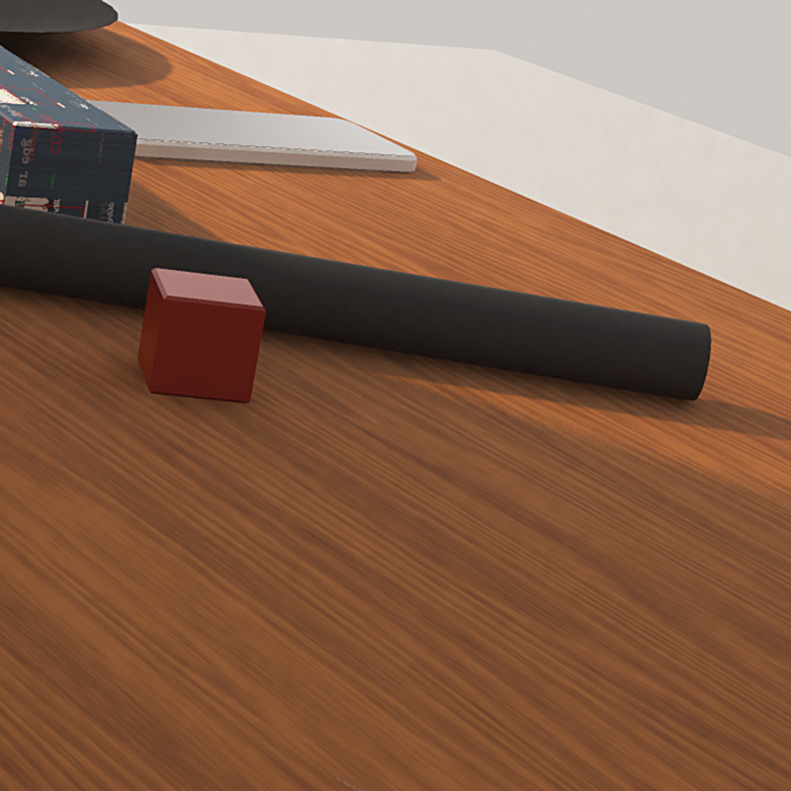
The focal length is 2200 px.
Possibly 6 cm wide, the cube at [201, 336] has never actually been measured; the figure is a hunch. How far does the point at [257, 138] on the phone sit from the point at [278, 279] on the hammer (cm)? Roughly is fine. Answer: 27 cm.
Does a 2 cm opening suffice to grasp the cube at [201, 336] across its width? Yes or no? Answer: No.
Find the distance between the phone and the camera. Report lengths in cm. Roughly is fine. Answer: 94 cm.
